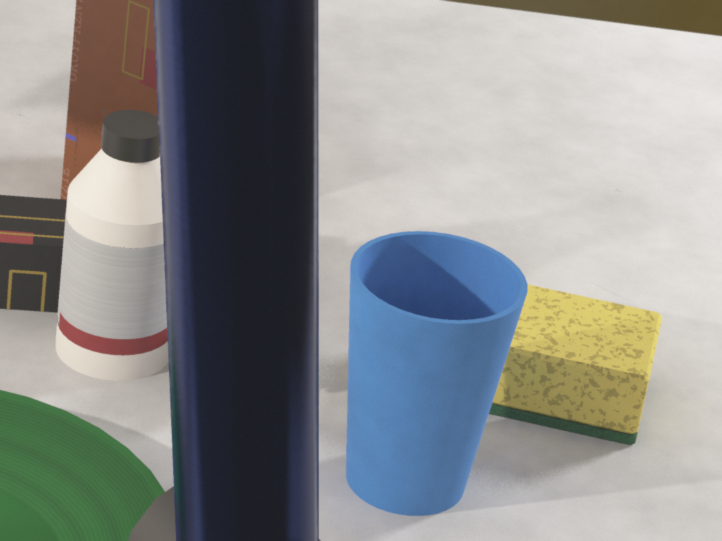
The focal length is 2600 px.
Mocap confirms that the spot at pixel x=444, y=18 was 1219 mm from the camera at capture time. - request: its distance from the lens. 1219 mm
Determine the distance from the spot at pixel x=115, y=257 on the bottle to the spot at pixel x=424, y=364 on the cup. 126 mm
